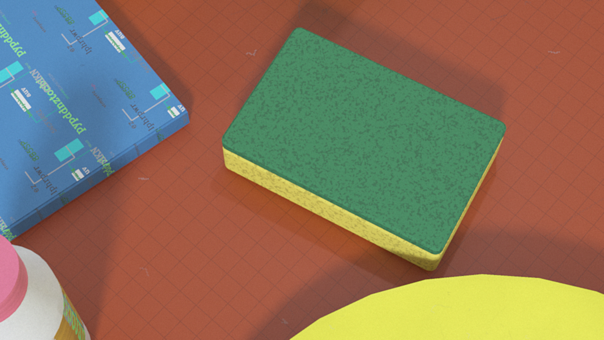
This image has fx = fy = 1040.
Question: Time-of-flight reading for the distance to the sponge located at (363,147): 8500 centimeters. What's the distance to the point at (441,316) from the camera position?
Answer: 41.2 centimeters

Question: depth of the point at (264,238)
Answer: 44.8 centimeters

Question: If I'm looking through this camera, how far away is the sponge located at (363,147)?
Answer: I think there's been a mix-up: it looks like 43.8 centimeters, not 8500 centimeters.

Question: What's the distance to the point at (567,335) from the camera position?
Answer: 41.1 centimeters

